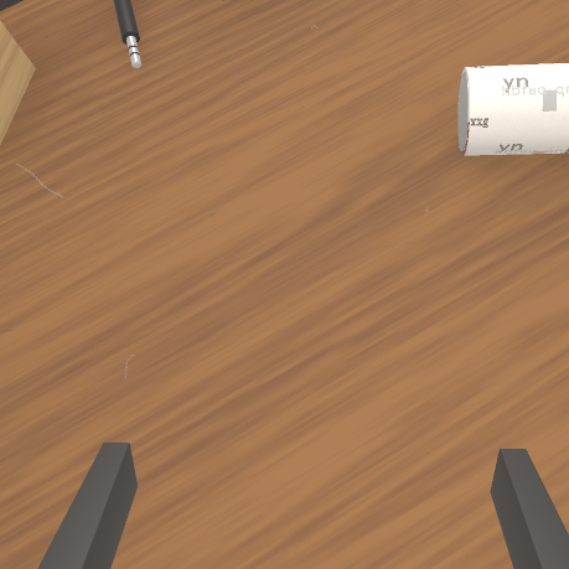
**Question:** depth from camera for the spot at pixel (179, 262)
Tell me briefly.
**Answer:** Around 0.188 m.

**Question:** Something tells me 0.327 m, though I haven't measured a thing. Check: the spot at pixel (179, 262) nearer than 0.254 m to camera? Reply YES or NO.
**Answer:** YES

